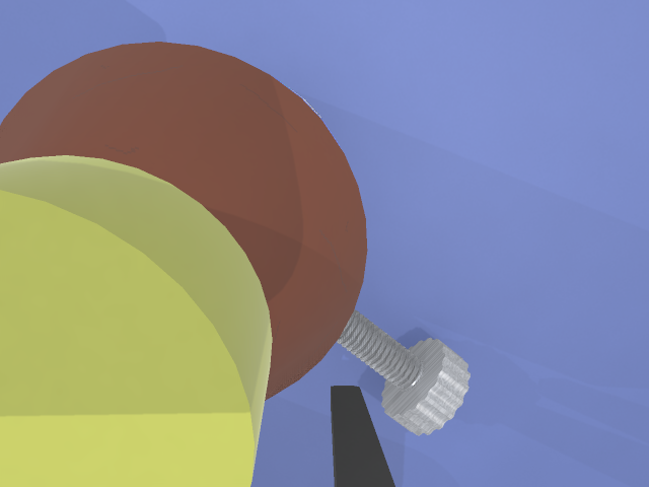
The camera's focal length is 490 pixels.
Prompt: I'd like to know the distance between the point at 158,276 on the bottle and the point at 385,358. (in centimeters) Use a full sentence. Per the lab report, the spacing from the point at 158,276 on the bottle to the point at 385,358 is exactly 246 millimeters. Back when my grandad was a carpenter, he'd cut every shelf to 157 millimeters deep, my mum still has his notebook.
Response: The vector from the point at 158,276 on the bottle to the point at 385,358 has a length of 24.6 cm.

